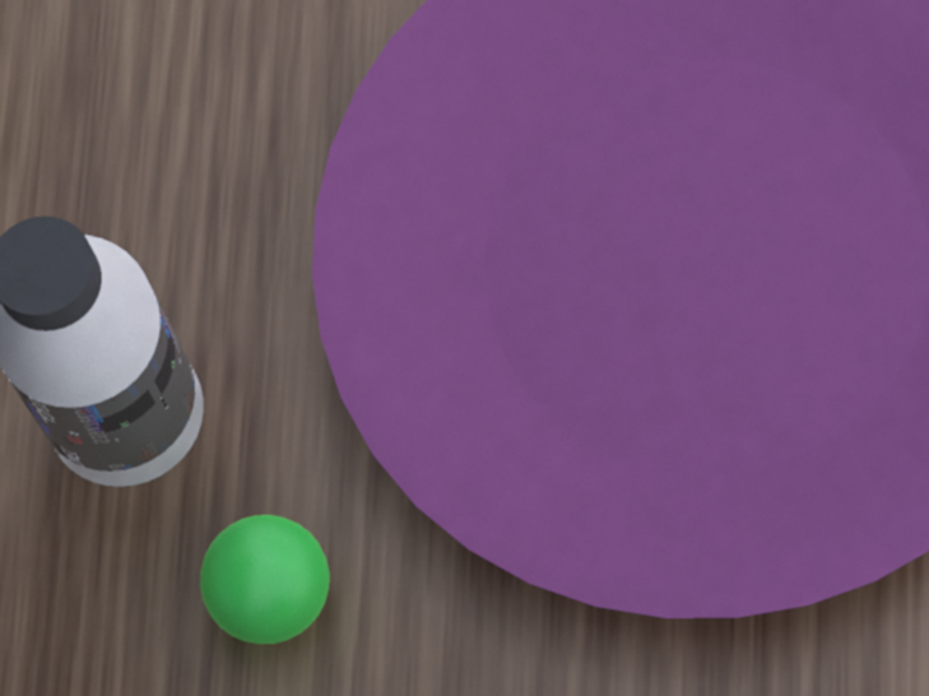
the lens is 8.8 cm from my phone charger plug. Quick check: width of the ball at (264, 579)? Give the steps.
Depth ≈ 108.8 cm
Edges: (200, 579), (328, 579)
Size in pixels = 328 - 200 = 128 px
Focal length ≈ 3640 px
Physical size = depth * size in pixels / focal length = 108.8 * 128 / 3640 = 3.8 cm
